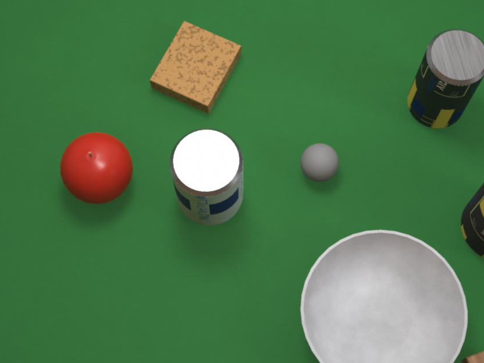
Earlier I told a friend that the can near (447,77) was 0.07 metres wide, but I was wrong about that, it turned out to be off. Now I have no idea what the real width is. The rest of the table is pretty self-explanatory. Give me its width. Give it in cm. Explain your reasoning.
Distance from the camera ≈ 92.7 cm
Endpoints: (420, 65), (474, 92)
Apparent size = √((474 − 420)² + (92 − 65)²) = 60 px
Focal length ≈ 880 px
Actual size = distance from the camera × apparent size ÷ focal length = 92.7 × 60 ÷ 880 = 6.3 cm
